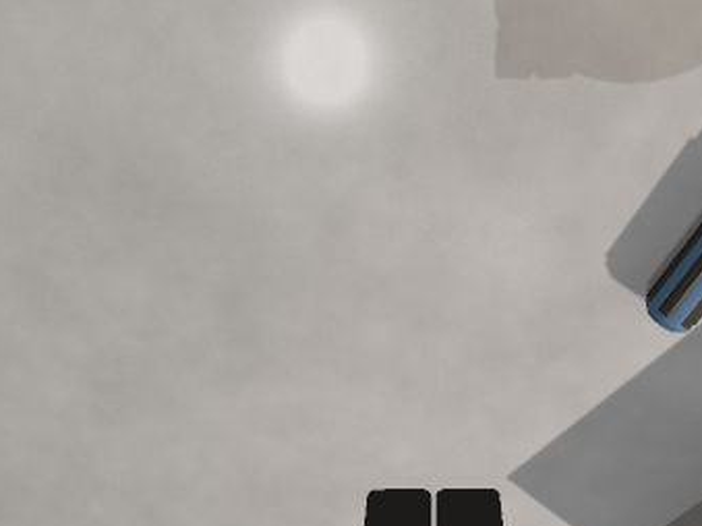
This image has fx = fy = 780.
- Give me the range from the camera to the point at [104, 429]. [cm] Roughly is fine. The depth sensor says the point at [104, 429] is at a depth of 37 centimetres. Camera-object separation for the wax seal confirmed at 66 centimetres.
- 37 centimetres
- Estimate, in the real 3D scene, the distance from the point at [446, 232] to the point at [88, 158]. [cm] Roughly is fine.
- approximately 14 centimetres
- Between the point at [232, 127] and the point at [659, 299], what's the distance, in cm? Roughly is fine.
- approximately 18 centimetres
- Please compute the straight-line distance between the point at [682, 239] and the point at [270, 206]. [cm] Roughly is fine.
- approximately 17 centimetres
